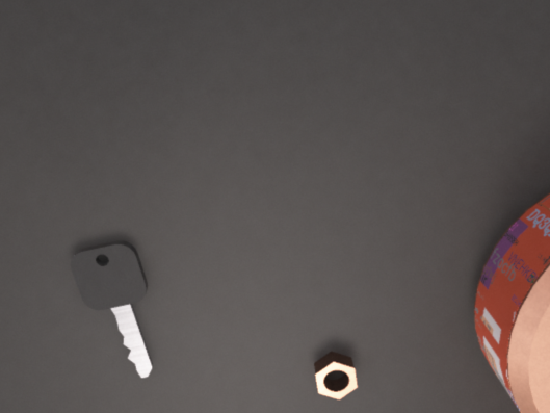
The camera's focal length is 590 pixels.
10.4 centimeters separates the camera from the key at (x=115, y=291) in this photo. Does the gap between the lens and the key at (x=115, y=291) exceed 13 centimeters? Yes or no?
no
